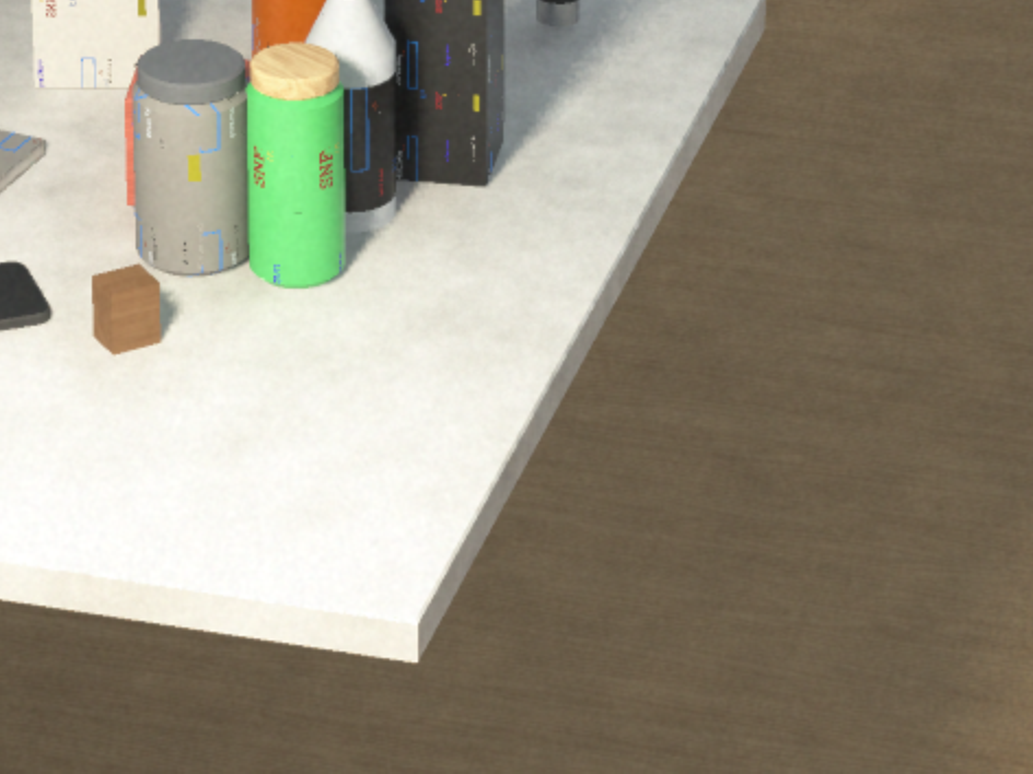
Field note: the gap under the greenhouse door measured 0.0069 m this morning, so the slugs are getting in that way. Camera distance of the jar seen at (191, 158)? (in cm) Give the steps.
True size ≈ 15.2 cm
Opposite edges: (188, 40), (192, 276)
Apparent size = √((192 − 188)² + (276 − 40)²) = 236 px
Focal length ≈ 5640 px
Depth = focal length × true size ÷ apparent size = 5640 × 15.2 ÷ 236 = 363.3 cm
